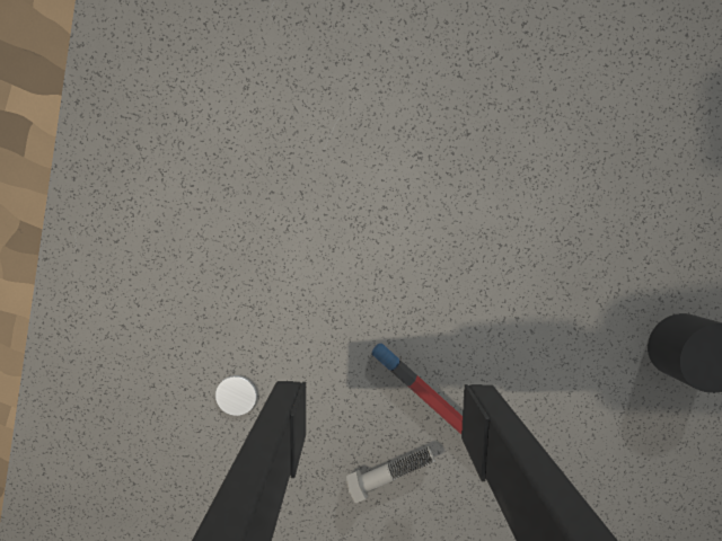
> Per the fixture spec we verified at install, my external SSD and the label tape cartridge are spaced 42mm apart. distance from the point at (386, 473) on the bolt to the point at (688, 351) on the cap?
Around 144mm
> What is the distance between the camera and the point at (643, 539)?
Around 197mm
